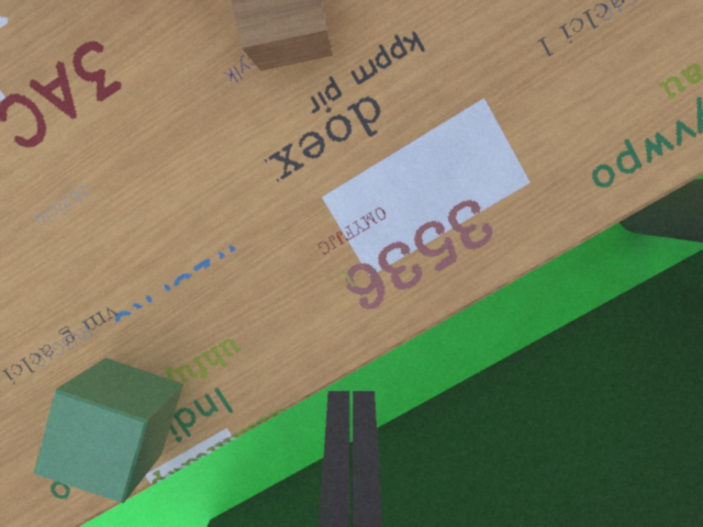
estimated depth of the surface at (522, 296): 84.8 cm.
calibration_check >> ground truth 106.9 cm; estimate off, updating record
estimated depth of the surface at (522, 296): 106.9 cm.
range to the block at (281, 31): 19.4 cm.
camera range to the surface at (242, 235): 24.3 cm.
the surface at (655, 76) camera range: 22.7 cm.
